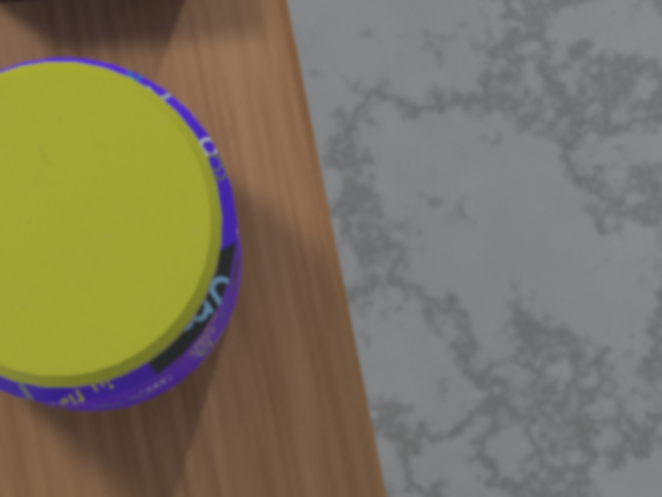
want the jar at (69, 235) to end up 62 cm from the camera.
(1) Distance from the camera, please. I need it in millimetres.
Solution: 702
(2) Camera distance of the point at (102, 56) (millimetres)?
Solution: 841
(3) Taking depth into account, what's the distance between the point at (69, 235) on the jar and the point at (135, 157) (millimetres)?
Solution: 20
